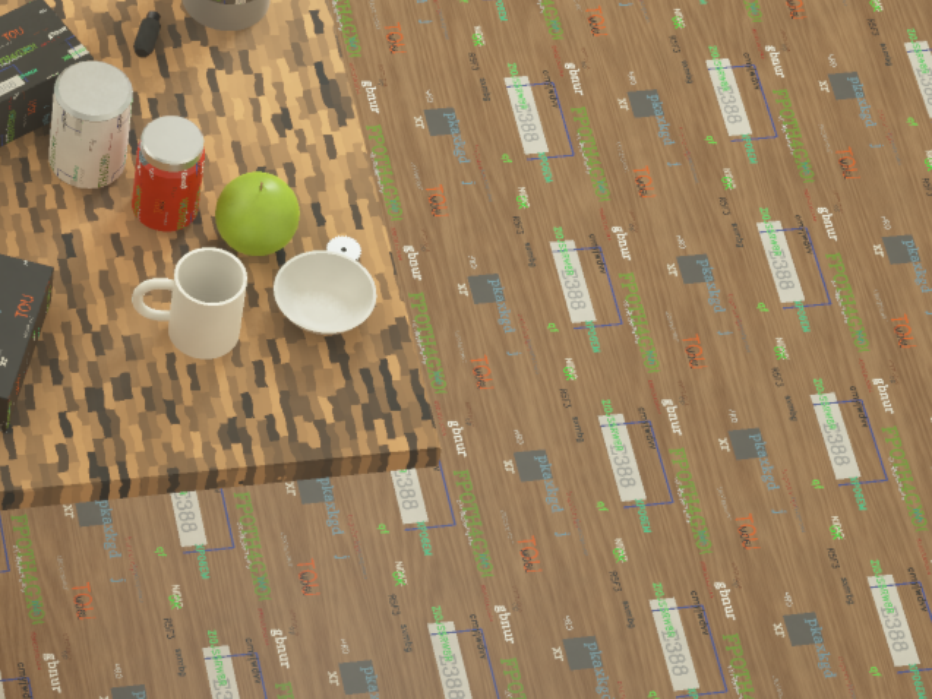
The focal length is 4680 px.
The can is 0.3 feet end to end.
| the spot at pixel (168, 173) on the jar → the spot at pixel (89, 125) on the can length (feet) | 0.2 |
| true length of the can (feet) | 0.3 |
